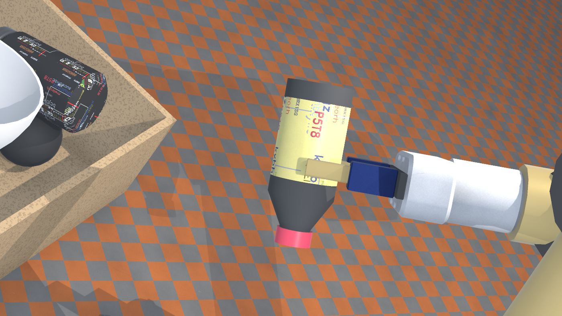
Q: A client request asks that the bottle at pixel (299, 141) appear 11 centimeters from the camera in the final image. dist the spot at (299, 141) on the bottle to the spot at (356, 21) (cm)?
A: 89.6 centimeters
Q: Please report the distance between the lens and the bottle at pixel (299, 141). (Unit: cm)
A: 76.3 centimeters
